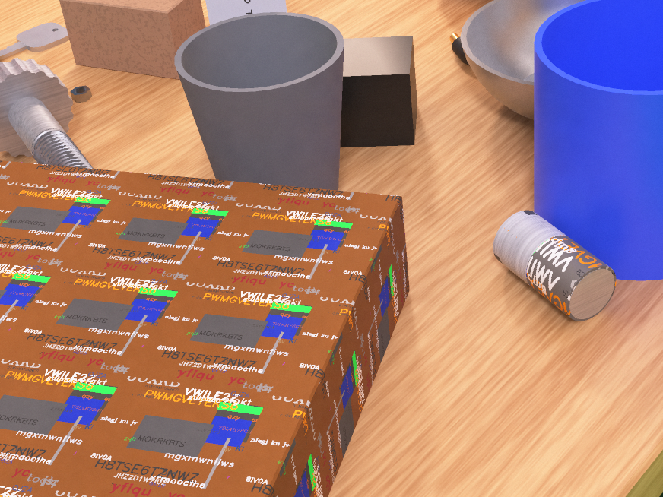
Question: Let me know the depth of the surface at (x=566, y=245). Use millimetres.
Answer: Its depth is about 486mm.

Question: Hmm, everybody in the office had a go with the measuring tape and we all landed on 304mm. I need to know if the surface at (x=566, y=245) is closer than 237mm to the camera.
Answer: No.

